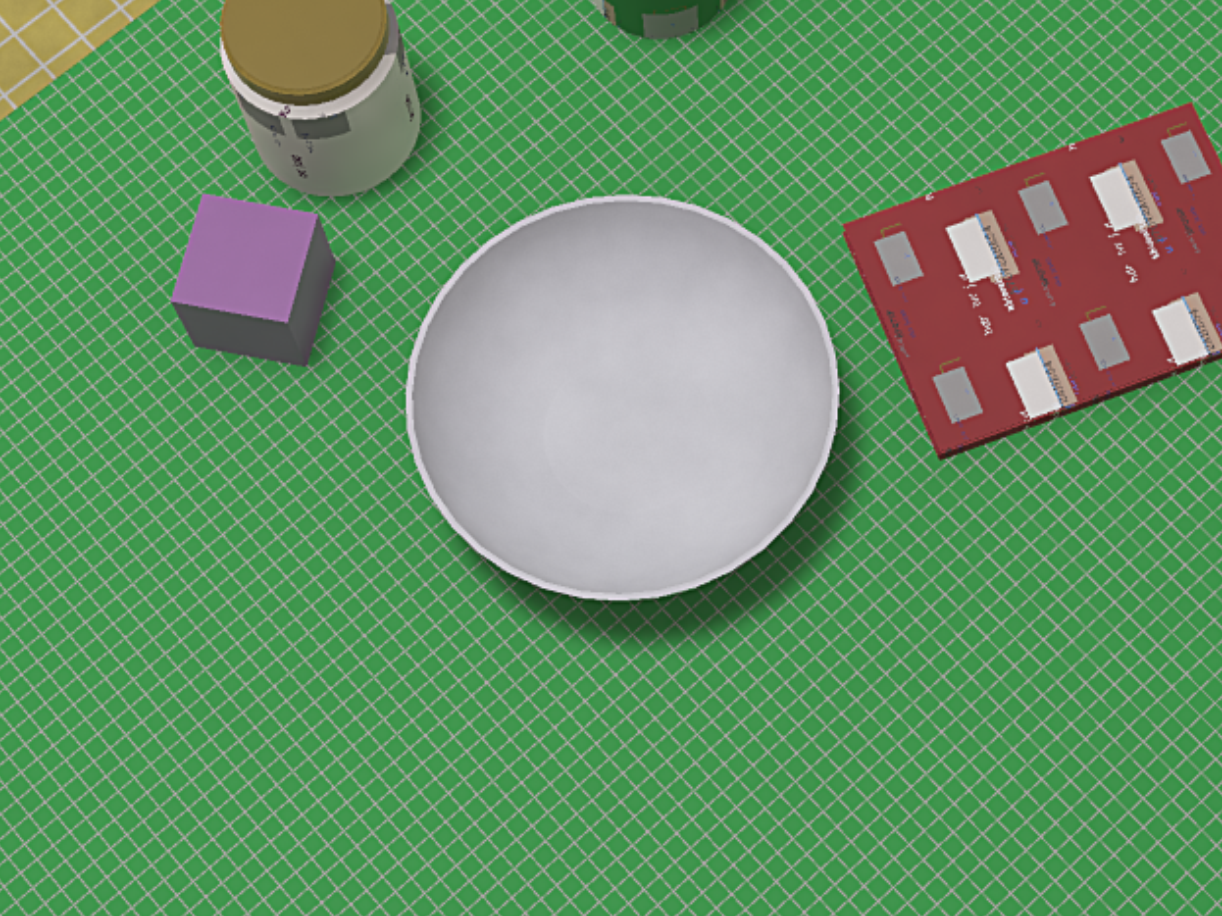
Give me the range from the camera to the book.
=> The camera depth at the book is 134 centimeters.
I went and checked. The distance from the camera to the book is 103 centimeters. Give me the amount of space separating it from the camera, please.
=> Along the camera's viewing axis, the book is 103 centimeters out.
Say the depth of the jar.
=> The camera sees the jar at a depth of 98 centimeters.
